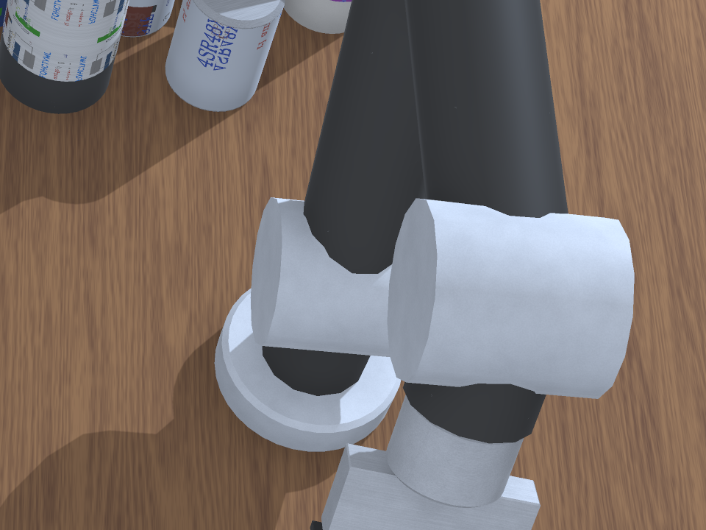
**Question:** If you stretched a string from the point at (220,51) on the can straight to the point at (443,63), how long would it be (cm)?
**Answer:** 45 centimetres

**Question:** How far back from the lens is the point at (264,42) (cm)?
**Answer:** 170 centimetres

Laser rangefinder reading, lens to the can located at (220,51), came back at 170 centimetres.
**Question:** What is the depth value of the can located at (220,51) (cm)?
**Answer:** 170 centimetres

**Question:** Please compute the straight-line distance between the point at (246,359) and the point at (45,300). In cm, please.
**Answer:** 16 centimetres

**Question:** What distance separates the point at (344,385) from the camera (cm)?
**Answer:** 160 centimetres

